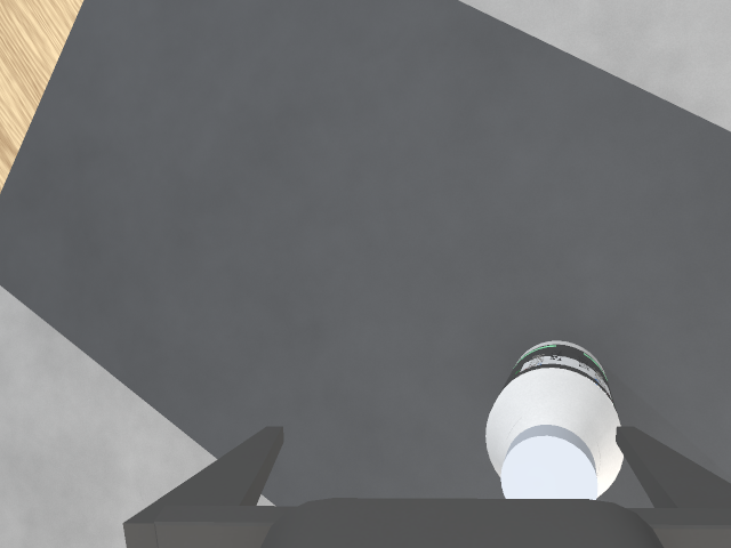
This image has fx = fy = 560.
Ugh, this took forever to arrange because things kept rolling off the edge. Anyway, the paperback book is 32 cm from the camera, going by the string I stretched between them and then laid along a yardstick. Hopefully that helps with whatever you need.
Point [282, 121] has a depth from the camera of 36.8 cm.
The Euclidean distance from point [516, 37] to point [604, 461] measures 23.5 cm.
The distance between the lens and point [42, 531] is 44.5 cm.
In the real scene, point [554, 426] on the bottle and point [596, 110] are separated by 19.3 cm, point to point.
